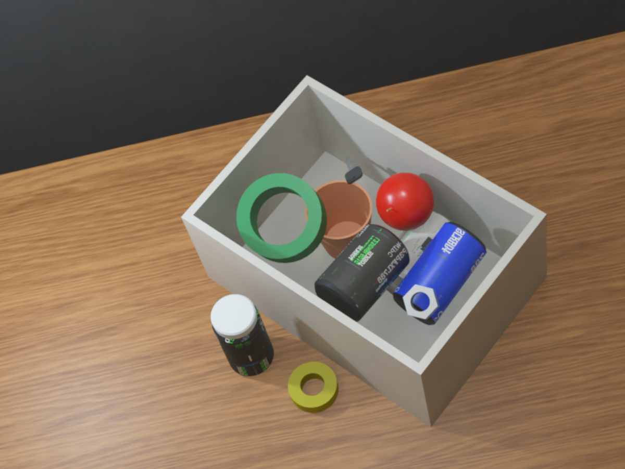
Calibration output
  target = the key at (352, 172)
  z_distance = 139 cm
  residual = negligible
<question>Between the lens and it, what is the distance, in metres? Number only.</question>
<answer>1.39</answer>
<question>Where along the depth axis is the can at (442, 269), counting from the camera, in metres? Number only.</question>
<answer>1.3</answer>
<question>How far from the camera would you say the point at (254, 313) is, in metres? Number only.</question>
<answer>1.3</answer>
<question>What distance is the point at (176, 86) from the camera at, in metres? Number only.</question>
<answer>1.69</answer>
